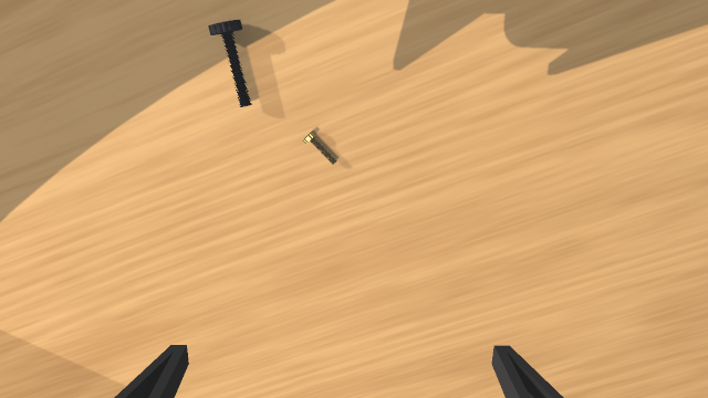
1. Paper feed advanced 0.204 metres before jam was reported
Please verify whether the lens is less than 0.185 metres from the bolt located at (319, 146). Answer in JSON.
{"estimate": false}
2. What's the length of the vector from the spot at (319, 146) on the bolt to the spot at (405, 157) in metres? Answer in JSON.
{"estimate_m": 0.043}
